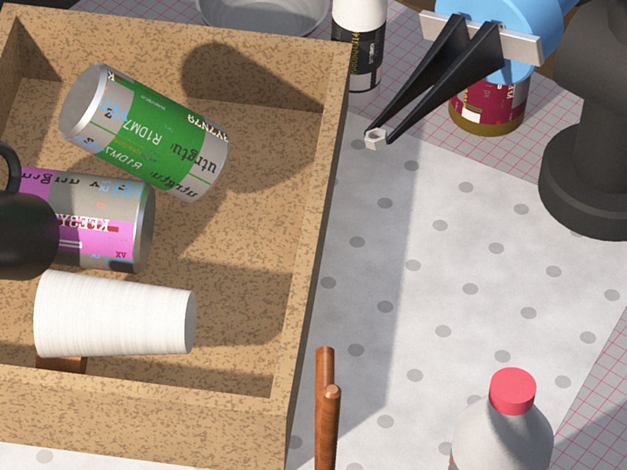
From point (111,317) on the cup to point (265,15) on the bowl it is 0.46 m.
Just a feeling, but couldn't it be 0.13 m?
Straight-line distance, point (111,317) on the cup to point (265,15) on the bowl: 0.46 m.
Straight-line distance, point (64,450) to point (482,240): 0.39 m.
